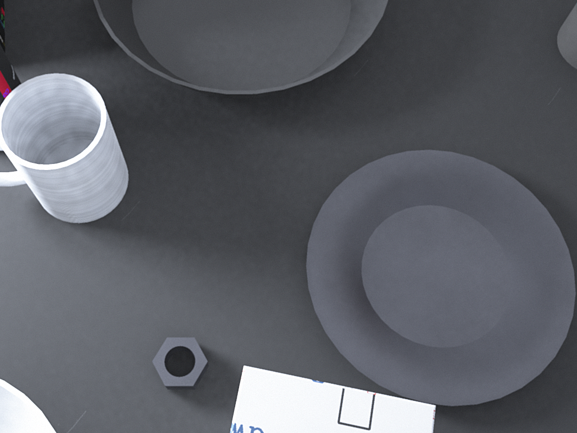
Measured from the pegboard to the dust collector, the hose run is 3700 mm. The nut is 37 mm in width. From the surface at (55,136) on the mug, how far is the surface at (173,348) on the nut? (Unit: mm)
219 mm
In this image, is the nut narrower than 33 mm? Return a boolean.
False
